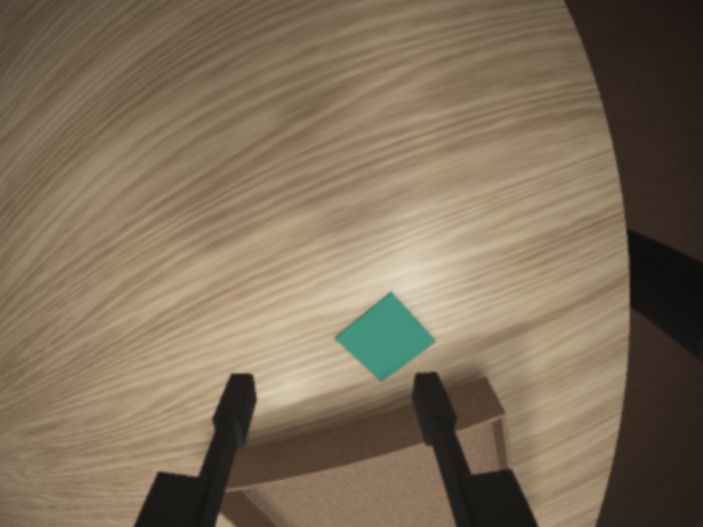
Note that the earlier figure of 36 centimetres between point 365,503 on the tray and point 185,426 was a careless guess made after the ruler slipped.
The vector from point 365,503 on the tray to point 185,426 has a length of 17.3 centimetres.
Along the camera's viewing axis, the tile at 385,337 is 21.4 centimetres out.
